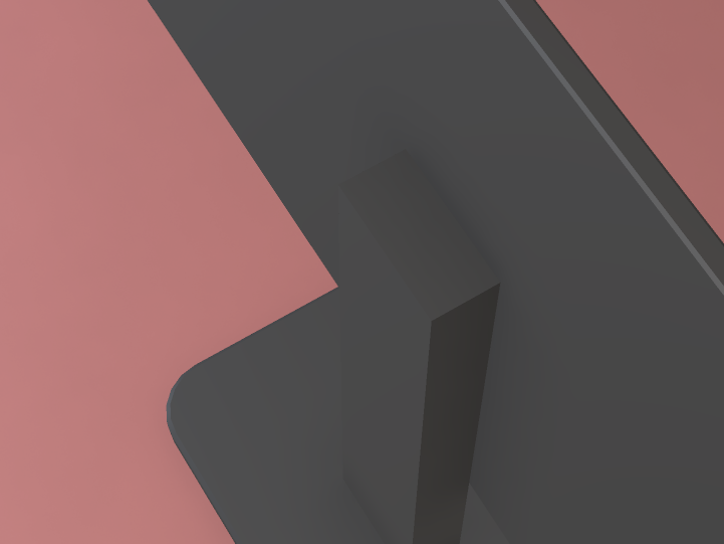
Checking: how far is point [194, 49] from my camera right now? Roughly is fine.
Approximately 82 cm.
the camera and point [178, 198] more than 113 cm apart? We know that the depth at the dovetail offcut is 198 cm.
No
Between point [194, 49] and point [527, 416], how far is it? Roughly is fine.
It comes to 26 cm.
